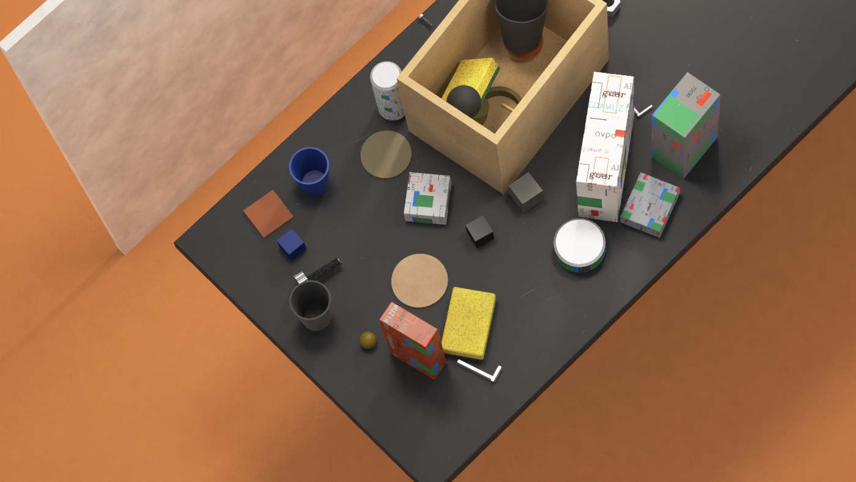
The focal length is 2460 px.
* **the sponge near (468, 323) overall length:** 0.11 m
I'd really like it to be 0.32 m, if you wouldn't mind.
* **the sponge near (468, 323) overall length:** 0.11 m
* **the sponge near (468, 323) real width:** 0.07 m
